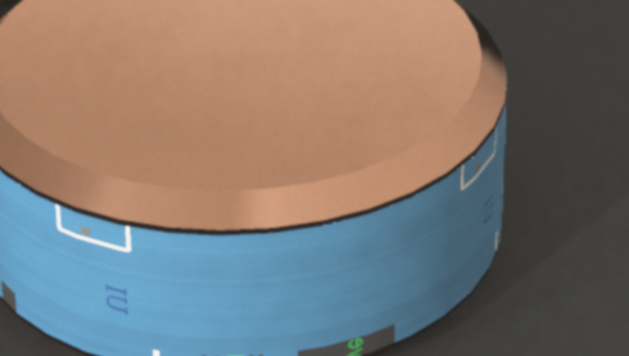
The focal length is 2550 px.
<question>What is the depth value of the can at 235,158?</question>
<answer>37.1 cm</answer>
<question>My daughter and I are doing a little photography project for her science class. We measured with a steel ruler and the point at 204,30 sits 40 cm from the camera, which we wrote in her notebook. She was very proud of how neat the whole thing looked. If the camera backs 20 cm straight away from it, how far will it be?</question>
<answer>60 cm</answer>
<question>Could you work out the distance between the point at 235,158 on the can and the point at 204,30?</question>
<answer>3.7 cm</answer>
